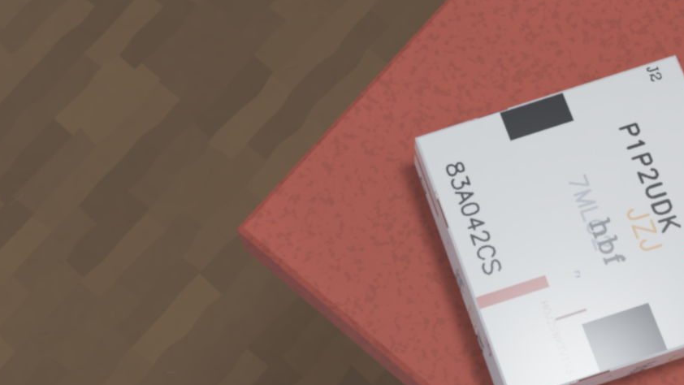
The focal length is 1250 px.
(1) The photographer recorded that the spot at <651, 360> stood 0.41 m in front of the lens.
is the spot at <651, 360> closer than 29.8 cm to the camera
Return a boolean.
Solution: false
